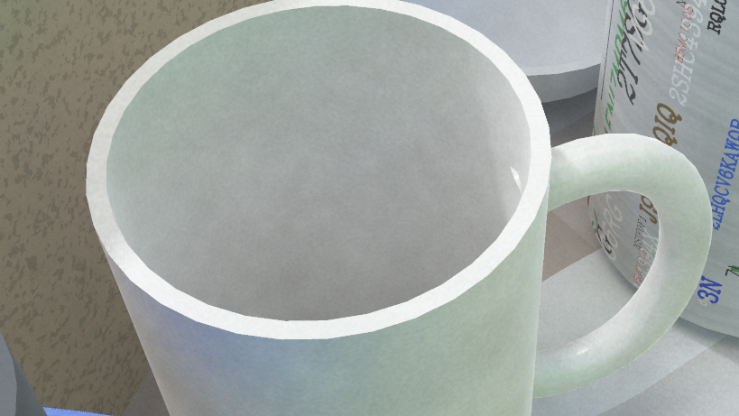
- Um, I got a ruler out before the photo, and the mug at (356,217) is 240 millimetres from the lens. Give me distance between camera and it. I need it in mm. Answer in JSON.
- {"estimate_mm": 240}
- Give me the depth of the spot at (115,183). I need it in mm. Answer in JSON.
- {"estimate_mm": 183}
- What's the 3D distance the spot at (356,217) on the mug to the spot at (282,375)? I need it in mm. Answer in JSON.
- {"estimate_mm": 80}
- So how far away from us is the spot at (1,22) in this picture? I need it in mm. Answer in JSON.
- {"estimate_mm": 197}
